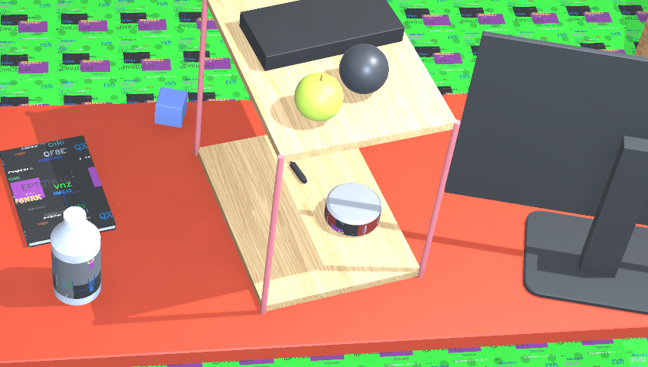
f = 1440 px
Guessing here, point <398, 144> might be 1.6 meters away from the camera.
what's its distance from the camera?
2.34 meters
